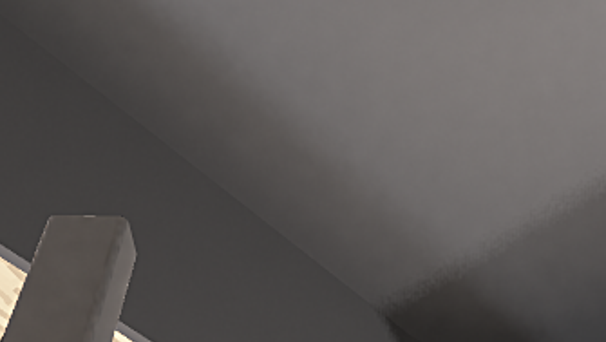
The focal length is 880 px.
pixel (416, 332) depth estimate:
0.27 meters
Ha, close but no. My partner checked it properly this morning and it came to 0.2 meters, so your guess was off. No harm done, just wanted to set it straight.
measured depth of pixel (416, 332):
0.2 meters
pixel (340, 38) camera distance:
0.152 meters
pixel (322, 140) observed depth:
0.167 meters
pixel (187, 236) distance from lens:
0.161 meters
